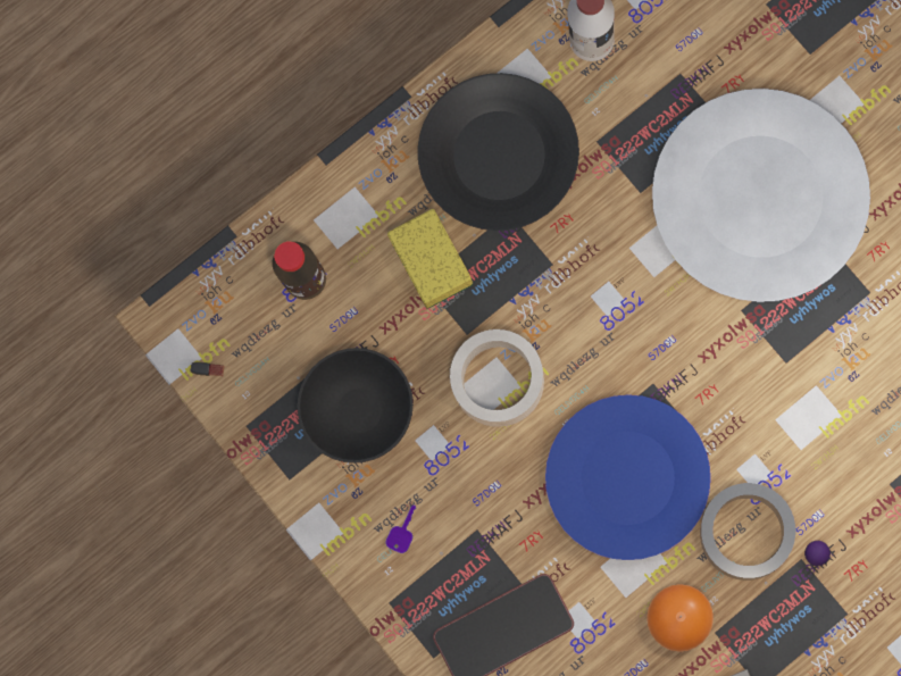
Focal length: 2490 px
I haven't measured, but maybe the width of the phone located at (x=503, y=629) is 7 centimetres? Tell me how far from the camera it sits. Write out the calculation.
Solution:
Physical size ≈ 6.7 cm
Opposite edges: (489, 602), (518, 658)
Size in pixels = √((518 - 489)² + (658 - 602)²) = 63 px
Depth = focal length · physical size / size in pixels = 2490 · 6.7 / 63 = 264.8 cm
